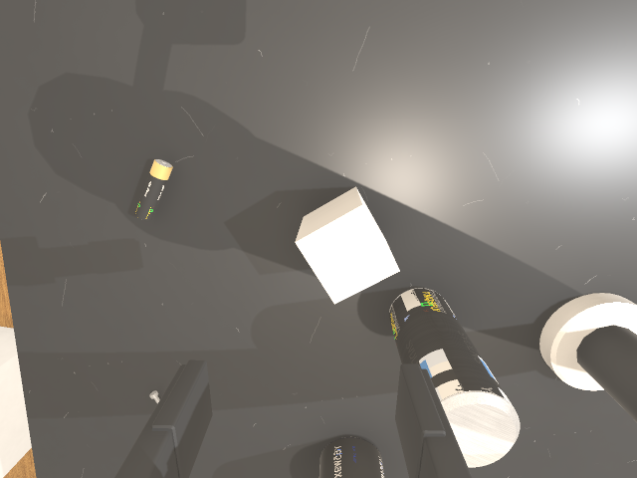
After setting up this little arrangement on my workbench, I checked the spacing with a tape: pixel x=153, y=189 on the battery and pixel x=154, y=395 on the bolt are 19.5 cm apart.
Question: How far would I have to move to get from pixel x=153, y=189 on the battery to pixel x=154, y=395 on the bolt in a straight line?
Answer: That's given as 19.5 cm.

